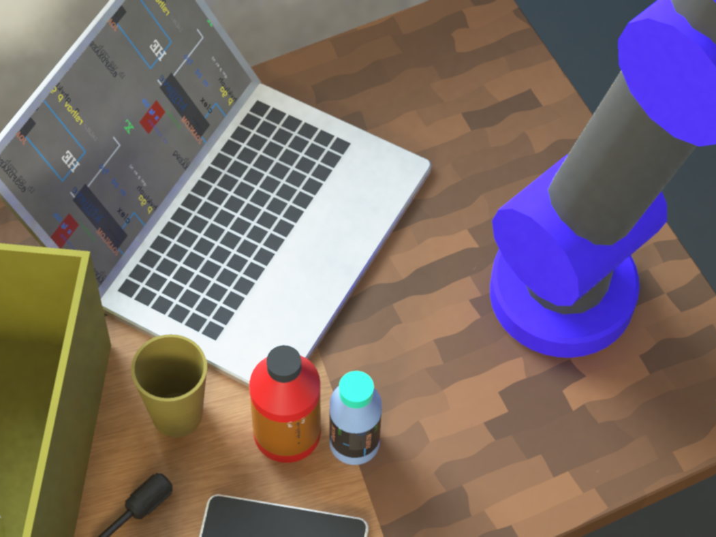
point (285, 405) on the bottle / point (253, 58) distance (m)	0.6
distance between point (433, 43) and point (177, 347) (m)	0.5
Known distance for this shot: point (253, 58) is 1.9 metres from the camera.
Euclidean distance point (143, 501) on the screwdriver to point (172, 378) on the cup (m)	0.1
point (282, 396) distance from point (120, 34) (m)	0.4
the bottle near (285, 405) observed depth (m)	1.4
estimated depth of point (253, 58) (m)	1.9
